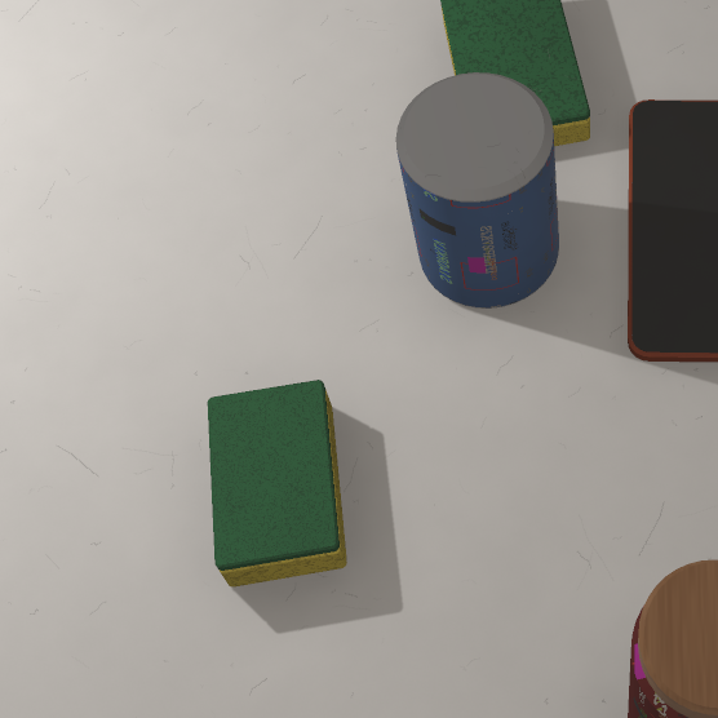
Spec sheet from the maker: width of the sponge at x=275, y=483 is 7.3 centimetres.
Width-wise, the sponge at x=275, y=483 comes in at 7.3 centimetres.
